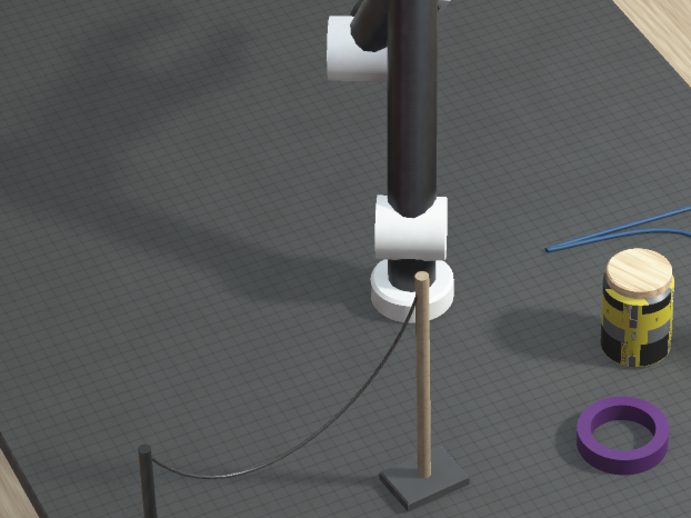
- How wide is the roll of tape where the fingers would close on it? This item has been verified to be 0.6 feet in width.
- 0.6 feet.
